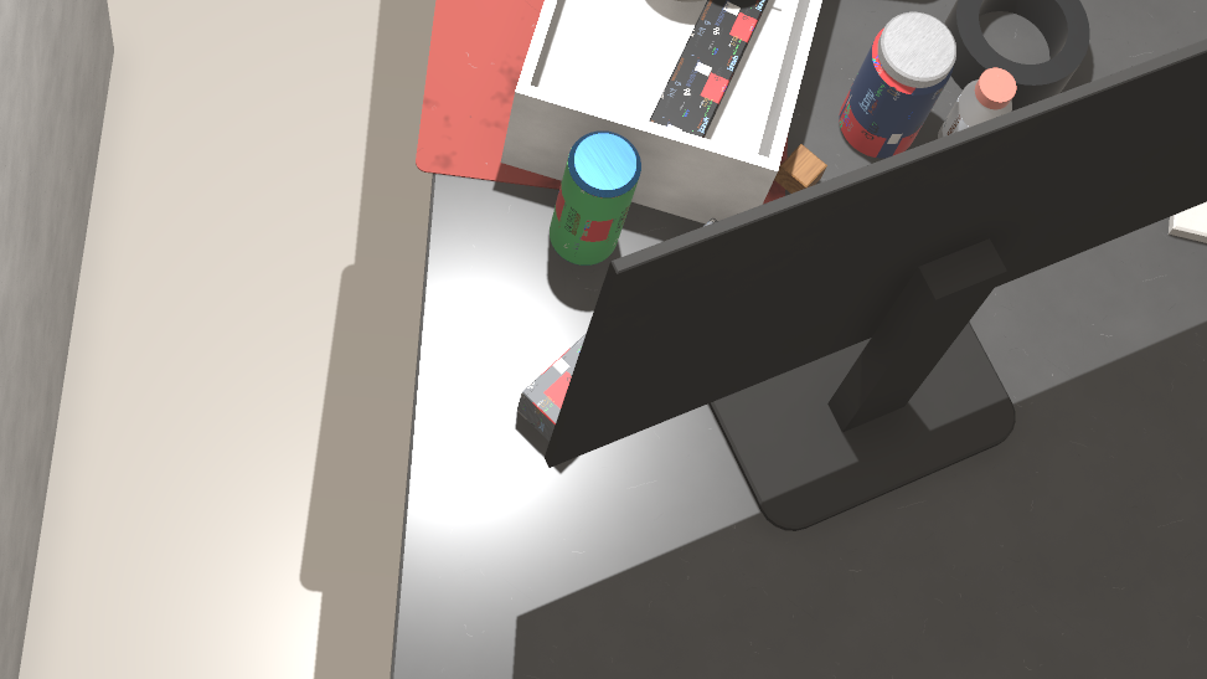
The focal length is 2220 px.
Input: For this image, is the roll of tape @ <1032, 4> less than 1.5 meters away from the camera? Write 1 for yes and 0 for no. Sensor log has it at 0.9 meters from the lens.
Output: 1
